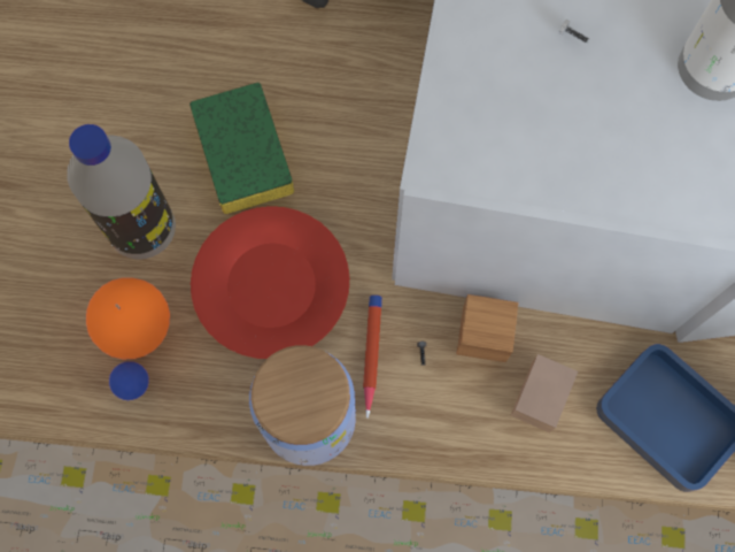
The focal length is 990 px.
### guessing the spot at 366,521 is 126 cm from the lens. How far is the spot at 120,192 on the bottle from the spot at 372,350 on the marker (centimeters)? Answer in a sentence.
A straight line from the spot at 120,192 on the bottle to the spot at 372,350 on the marker would be 27 cm long.

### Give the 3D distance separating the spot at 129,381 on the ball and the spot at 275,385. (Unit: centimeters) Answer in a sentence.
The segment joining the spot at 129,381 on the ball and the spot at 275,385 has a length of 17 cm.

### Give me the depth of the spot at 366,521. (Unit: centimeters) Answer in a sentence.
The depth of the spot at 366,521 is 174 cm.

